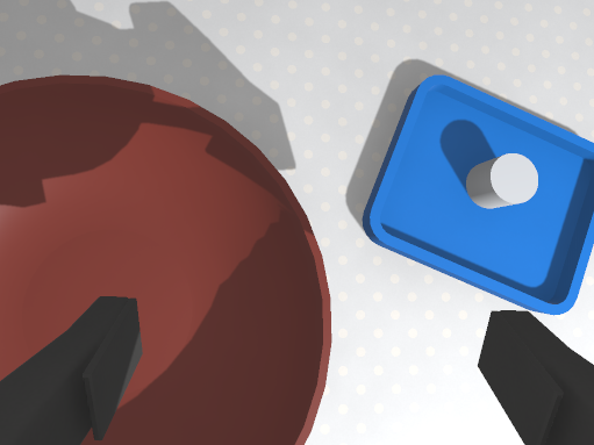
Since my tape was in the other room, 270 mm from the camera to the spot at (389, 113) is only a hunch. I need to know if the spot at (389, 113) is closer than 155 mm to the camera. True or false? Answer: False
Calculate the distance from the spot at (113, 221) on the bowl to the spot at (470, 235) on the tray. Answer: Around 165 mm.
